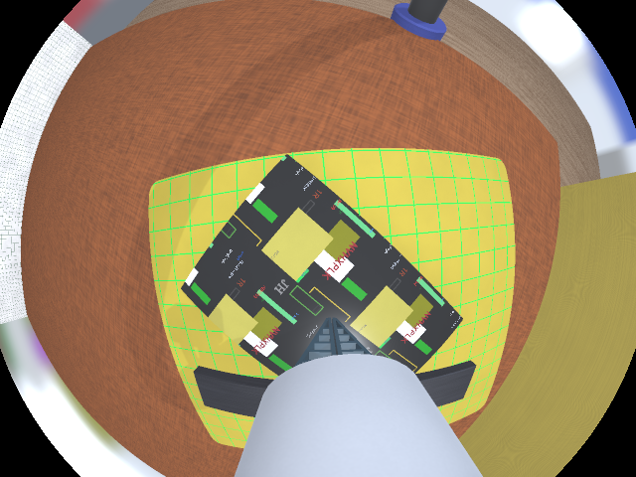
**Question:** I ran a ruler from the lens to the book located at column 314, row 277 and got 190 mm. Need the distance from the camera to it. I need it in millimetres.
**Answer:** 190

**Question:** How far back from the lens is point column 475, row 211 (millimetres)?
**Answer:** 212

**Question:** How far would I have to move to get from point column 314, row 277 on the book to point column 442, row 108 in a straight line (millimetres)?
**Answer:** 275

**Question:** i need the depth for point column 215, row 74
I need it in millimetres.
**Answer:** 210

